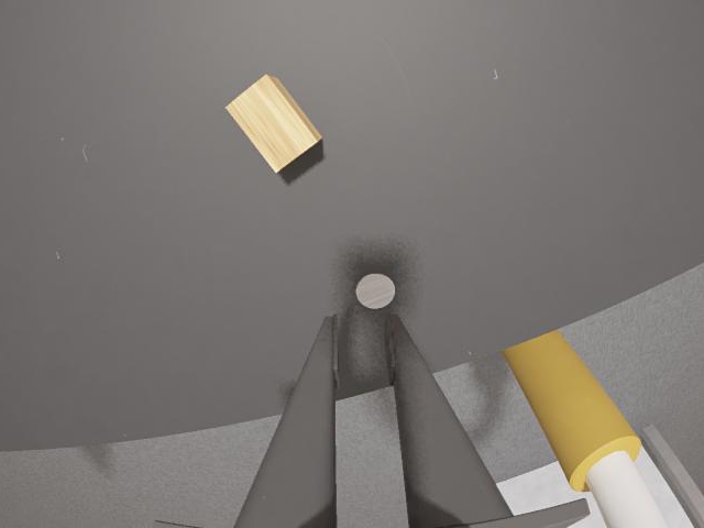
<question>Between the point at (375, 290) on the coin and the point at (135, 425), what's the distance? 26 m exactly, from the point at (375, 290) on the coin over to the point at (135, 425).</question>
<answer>That 26 m doesn't fit this picture. I'd estimate 26 centimeters.</answer>
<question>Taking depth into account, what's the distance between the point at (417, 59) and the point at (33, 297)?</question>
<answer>34.1 centimeters.</answer>
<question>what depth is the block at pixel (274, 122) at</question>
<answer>18.1 centimeters.</answer>
